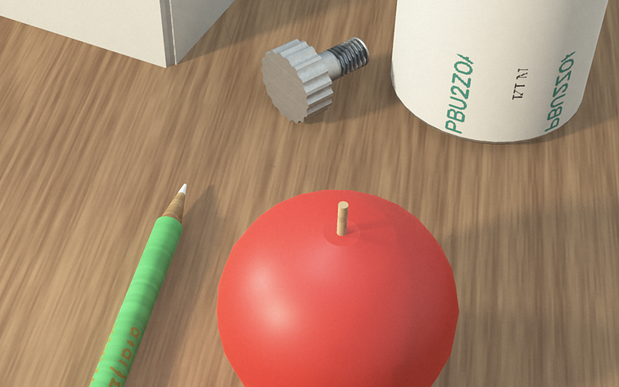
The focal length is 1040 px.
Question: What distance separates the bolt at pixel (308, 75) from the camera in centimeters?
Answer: 37.1 centimetres.

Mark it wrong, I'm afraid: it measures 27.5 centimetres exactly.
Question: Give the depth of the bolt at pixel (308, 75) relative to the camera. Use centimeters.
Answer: 27.5 centimetres.

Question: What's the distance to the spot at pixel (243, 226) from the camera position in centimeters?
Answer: 26.1 centimetres.

